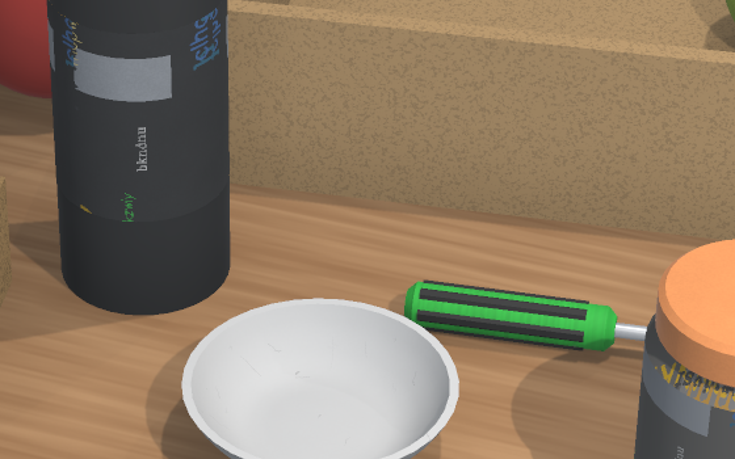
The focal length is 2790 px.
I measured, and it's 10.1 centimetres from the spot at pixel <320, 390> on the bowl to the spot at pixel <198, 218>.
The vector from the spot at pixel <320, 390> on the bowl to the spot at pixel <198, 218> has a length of 10.1 centimetres.
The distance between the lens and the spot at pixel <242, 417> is 124.1 centimetres.
